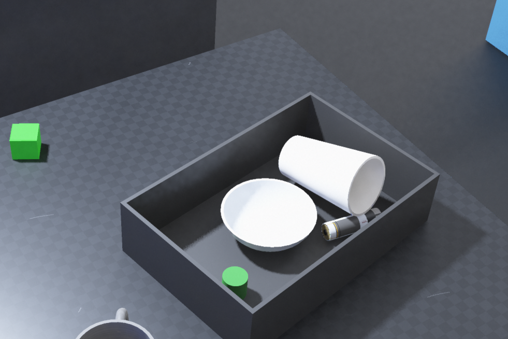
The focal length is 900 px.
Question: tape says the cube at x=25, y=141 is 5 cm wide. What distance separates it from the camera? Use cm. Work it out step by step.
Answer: Physical size: about 5.0 cm, as given
Endpoints: (10, 141), (41, 141)
Size in pixels = 41 - 10 = 31 px
Depth = focal length * physical size / size in pixels = 900 * 5.0 / 31 = 145.2 cm
